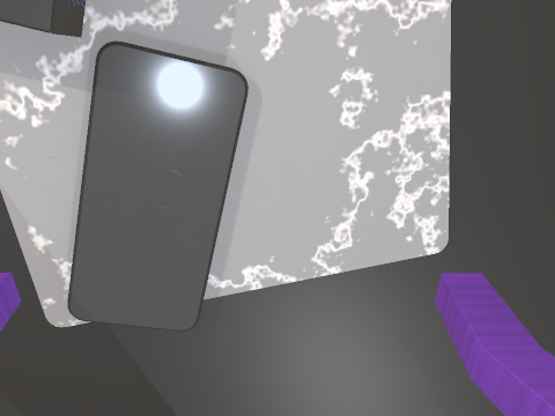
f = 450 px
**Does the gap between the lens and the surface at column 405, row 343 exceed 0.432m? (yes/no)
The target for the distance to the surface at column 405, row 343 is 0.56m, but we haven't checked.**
no

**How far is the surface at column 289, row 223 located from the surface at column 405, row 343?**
0.129m

